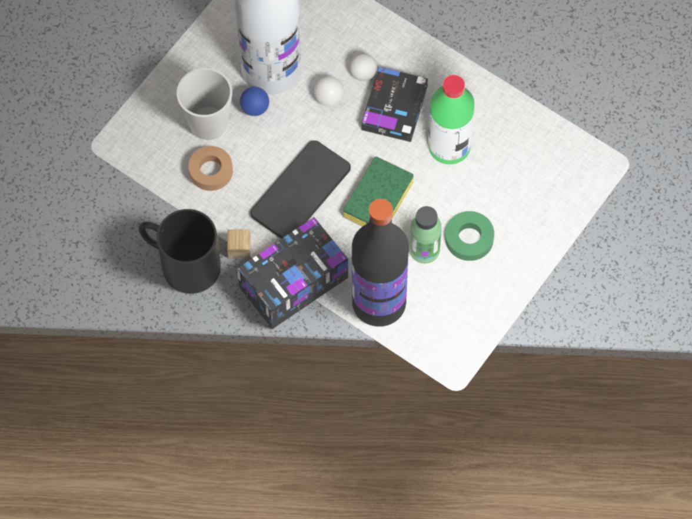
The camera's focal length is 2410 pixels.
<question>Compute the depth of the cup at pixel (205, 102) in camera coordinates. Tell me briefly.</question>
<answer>I'd say 3.47 m.</answer>
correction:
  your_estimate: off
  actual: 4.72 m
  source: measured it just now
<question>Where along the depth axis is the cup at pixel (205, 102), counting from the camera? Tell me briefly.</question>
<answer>It's 4.72 m away.</answer>
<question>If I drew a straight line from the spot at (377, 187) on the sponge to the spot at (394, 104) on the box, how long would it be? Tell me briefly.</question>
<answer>It comes to 0.18 m.</answer>
